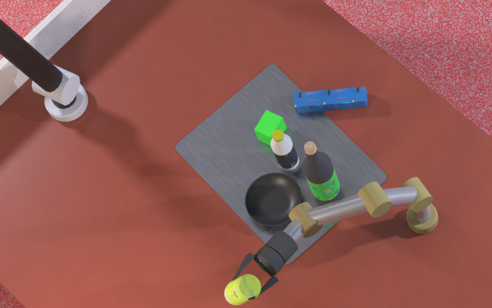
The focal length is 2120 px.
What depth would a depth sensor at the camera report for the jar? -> 5.2 metres
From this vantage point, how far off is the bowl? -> 5.6 metres
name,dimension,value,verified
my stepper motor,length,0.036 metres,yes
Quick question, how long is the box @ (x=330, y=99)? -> 0.2 metres
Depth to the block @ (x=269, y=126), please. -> 5.7 metres
